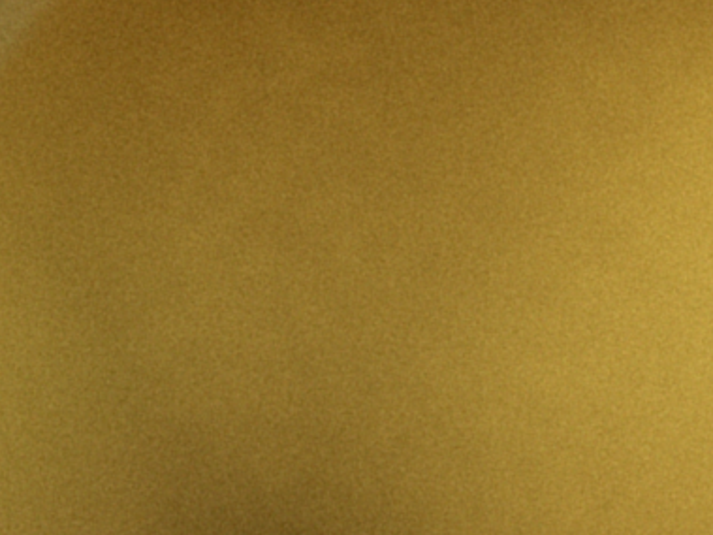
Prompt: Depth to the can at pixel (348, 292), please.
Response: 0.5 inches

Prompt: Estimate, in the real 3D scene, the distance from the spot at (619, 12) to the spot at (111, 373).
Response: 0.4 inches

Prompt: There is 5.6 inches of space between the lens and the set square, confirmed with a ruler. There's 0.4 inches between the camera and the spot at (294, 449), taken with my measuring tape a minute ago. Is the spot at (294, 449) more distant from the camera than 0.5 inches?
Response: Nope

